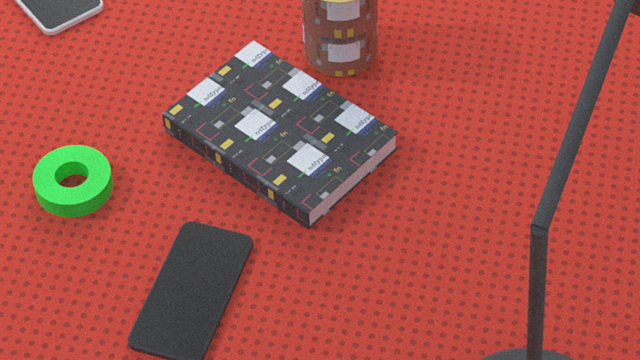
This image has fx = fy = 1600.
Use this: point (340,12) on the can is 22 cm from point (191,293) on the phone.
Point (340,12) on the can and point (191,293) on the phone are 22 cm apart.
